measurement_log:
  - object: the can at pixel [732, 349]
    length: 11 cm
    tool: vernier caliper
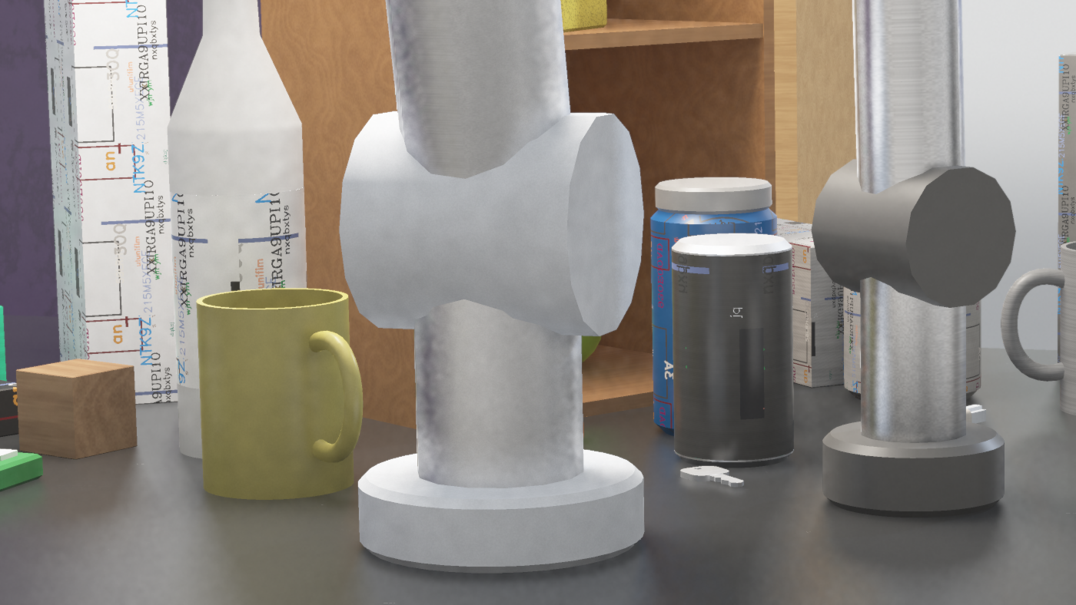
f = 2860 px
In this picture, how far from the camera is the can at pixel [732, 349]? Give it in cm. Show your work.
Physical span = 11.0 cm (your figure)
Endpoints: (731, 233), (734, 467)
Span in the image = √((734 - 731)² + (467 - 233)²) = 234 px
Distance = focal length × physical span / span in the image = 2860 × 11.0 / 234 = 134.4 cm
